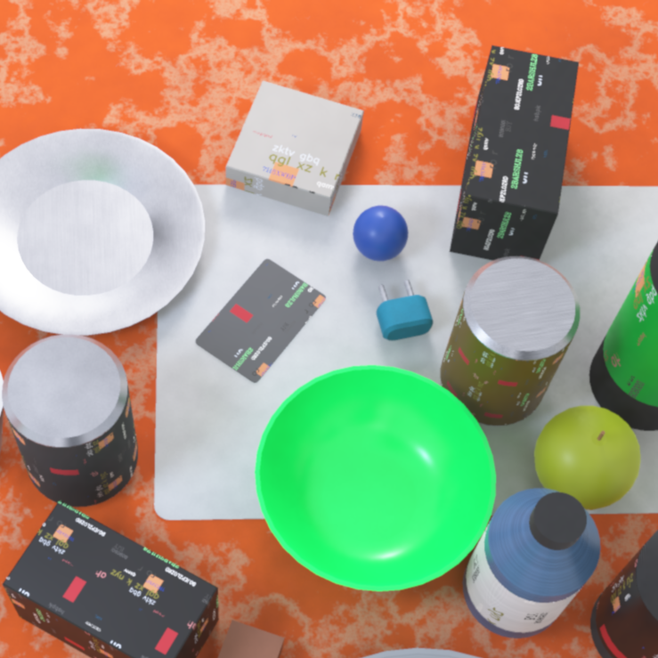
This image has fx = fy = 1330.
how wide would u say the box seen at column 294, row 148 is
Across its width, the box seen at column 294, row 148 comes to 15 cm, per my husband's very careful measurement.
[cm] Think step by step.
True span = 15.0 cm, as given
There's nothing to calculate: the width is 15.0 cm.
